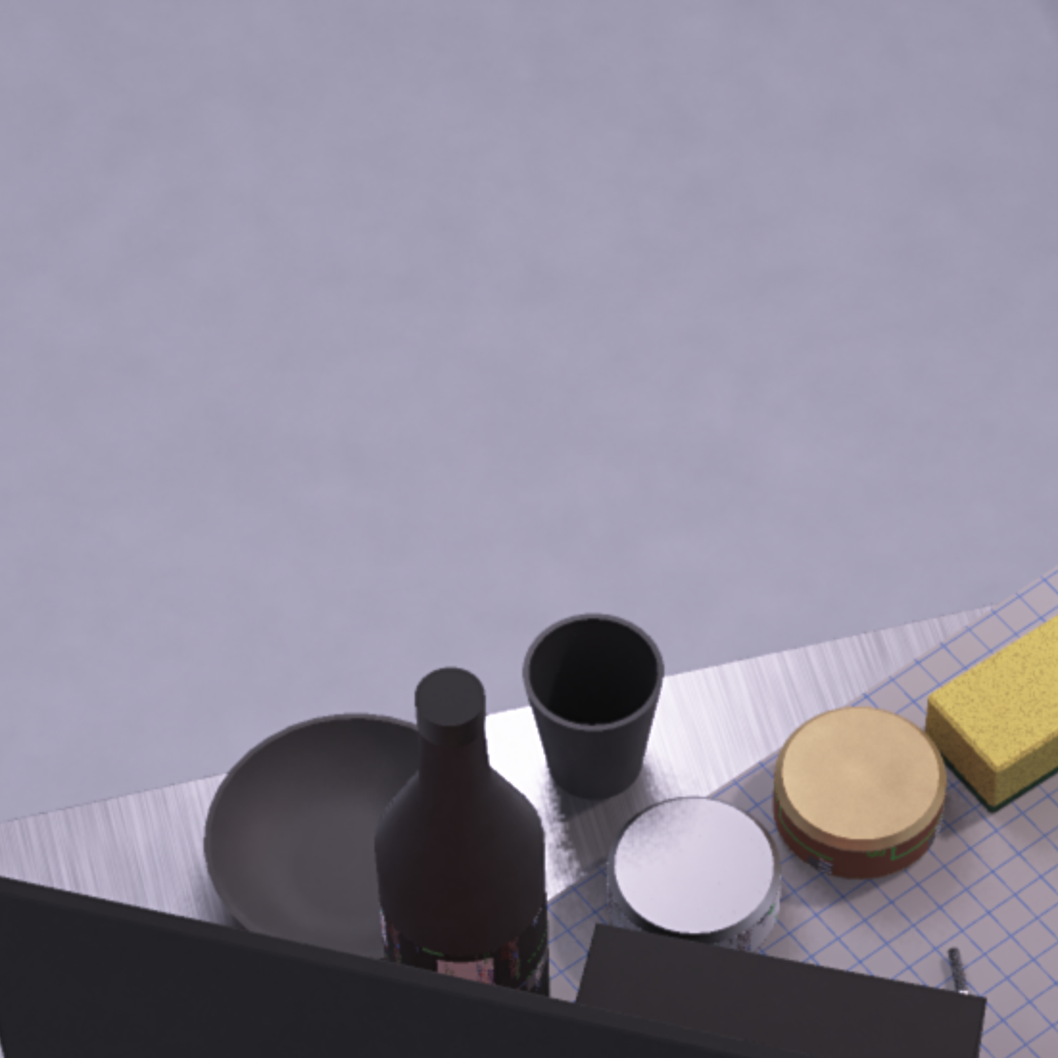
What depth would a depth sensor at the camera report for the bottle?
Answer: roughly 1.88 m
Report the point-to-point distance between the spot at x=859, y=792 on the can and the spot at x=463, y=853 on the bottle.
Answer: roughly 0.3 m
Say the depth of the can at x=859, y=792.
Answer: roughly 2.11 m
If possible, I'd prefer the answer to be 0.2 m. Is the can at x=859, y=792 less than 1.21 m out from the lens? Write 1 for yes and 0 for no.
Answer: 0
